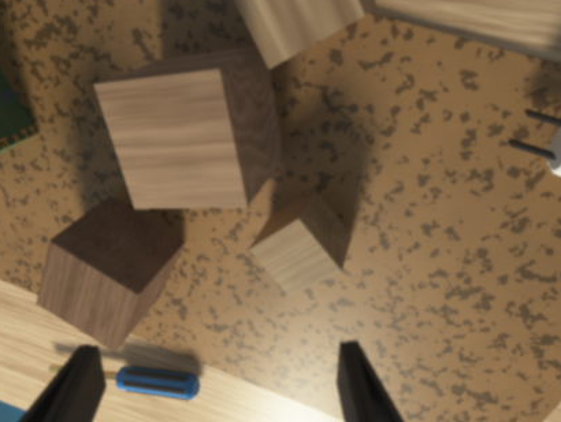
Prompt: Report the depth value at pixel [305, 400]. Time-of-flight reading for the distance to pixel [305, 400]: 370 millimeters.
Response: The depth is 370 millimeters.

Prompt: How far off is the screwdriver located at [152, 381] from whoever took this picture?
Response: It's 391 millimeters away.

